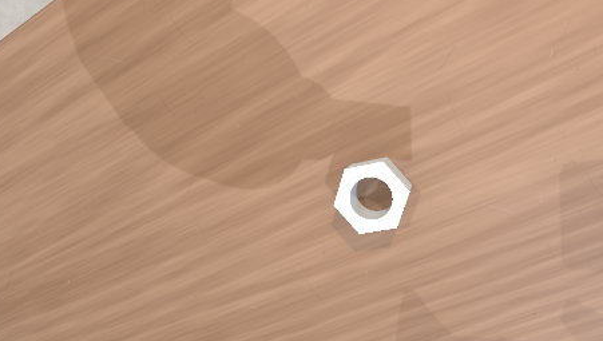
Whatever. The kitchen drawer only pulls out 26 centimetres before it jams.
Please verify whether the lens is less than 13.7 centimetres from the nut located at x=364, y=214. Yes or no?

no

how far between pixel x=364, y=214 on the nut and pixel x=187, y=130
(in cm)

10.5 centimetres

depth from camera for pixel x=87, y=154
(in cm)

26.4 centimetres

